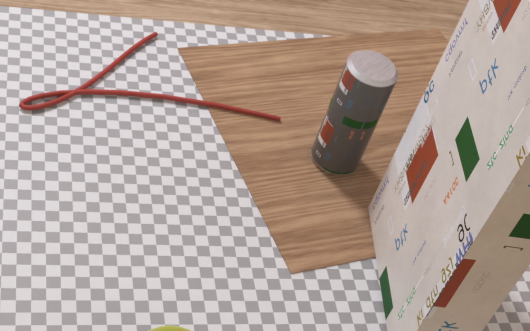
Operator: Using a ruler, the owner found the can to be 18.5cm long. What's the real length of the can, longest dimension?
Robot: 18.5cm
